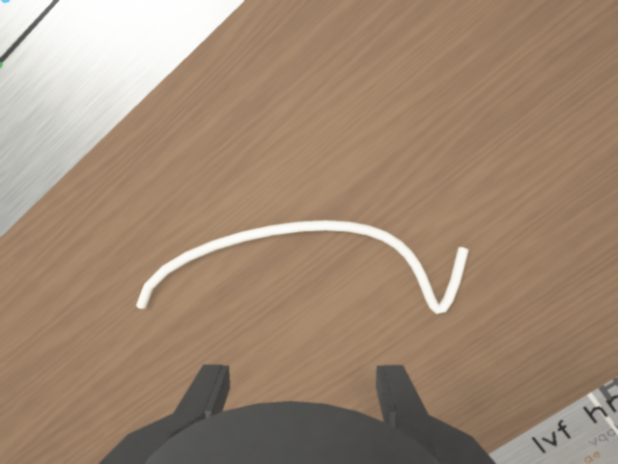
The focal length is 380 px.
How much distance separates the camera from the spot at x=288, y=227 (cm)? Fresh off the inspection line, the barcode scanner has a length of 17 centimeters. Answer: 23
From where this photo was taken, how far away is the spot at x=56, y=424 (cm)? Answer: 27
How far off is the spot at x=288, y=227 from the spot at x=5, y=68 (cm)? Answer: 18
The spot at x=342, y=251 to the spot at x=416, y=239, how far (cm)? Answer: 5
